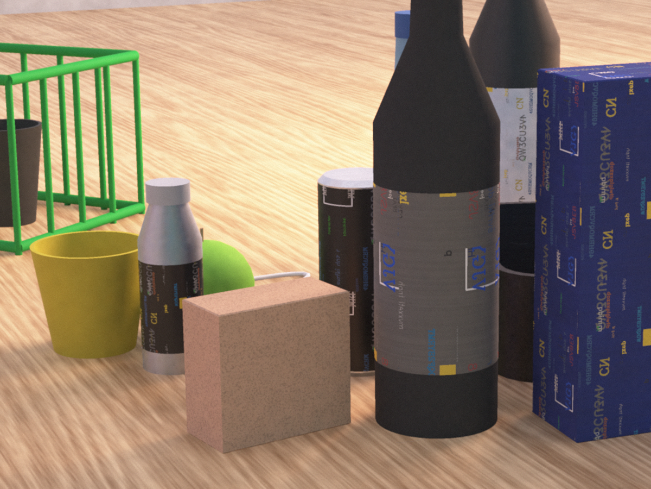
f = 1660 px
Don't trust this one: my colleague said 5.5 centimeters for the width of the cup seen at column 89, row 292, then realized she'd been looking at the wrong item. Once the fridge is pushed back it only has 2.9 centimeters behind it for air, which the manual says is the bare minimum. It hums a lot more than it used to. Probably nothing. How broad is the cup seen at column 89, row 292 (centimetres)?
about 6.8 centimeters

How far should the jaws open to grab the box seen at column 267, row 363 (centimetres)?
about 10.1 centimeters

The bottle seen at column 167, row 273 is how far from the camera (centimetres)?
about 110.7 centimeters

